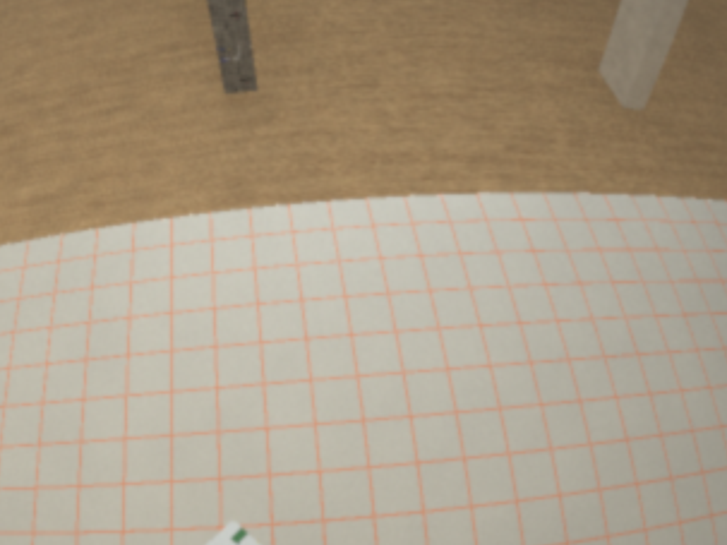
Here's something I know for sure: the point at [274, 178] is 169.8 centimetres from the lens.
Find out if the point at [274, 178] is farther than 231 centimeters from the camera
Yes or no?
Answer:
no
